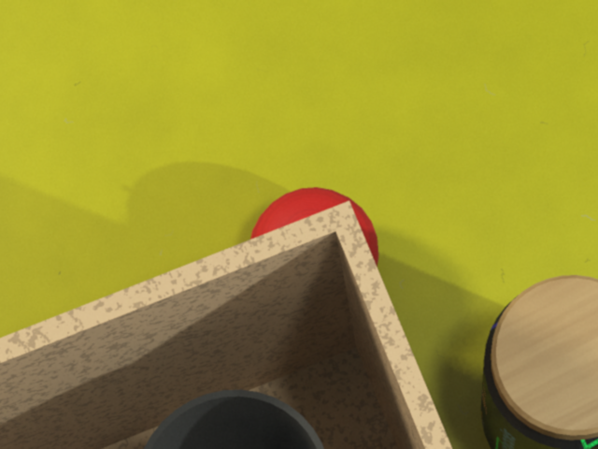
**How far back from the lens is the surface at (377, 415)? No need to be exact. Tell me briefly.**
About 45in.

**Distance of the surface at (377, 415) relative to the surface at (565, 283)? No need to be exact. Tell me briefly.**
Close to 6in.

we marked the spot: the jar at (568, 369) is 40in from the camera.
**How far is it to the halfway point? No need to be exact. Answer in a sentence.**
Going by the figure you gave, it's 20in.

